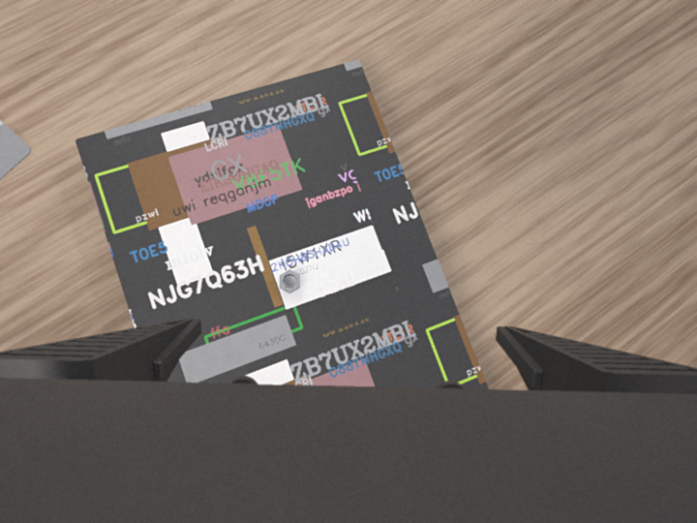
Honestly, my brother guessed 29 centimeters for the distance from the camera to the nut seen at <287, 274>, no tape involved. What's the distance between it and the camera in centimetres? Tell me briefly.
21.1 centimeters.
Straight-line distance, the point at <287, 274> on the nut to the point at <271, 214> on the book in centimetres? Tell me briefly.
About 3.1 centimeters apart.
